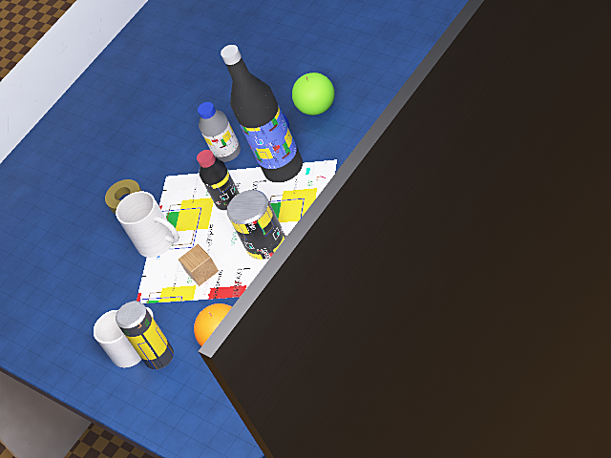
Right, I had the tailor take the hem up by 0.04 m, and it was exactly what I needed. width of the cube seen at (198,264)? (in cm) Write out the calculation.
Distance ≈ 232.7 cm
Opposite edges: (187, 273), (209, 256)
Size in the image = sqrt((209 - 187)^2 + (273 - 256)^2) = 28 px
Focal length ≈ 1350 px
Physical size = distance * size in the image / focal length = 232.7 * 28 / 1350 = 4.8 cm
